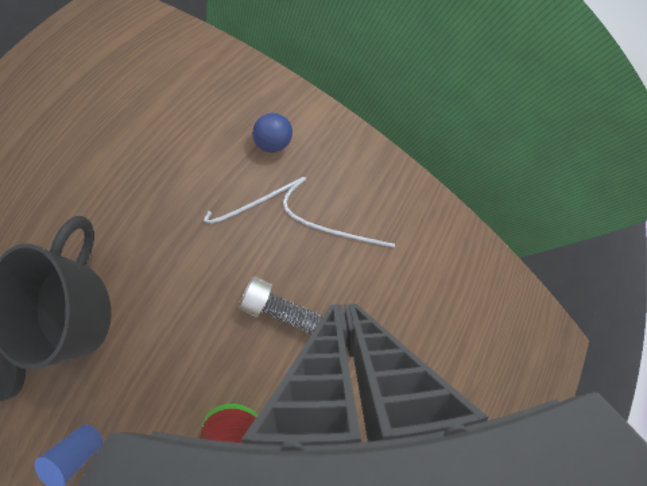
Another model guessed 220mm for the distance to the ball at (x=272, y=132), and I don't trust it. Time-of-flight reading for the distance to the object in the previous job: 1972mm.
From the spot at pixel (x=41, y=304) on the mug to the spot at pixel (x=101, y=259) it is 81mm.
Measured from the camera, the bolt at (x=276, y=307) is 245mm away.
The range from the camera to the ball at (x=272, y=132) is 265mm.
